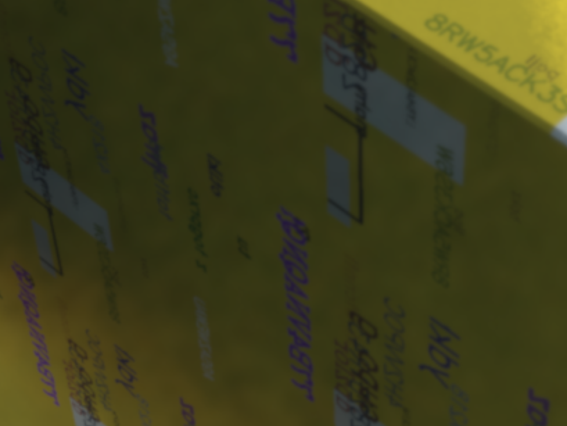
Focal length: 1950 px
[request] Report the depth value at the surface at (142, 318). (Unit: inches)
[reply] roughly 14.9 in
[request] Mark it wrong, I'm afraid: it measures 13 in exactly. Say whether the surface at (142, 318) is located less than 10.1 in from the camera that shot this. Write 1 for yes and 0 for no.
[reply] 0
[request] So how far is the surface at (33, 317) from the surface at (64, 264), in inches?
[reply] roughly 1.2 in
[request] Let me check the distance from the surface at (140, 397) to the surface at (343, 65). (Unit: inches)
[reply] roughly 5.2 in
